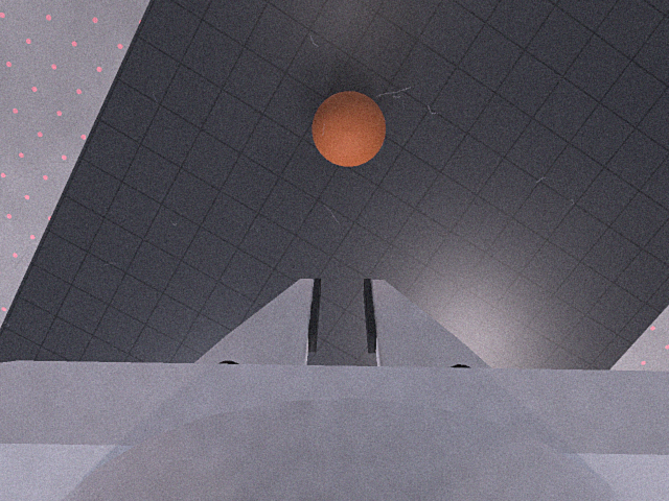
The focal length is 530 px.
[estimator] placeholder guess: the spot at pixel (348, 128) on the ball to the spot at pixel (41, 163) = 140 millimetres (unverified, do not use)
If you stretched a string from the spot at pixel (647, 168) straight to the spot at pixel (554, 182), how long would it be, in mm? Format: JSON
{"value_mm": 53}

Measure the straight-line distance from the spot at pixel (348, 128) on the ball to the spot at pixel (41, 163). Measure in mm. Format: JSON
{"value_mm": 189}

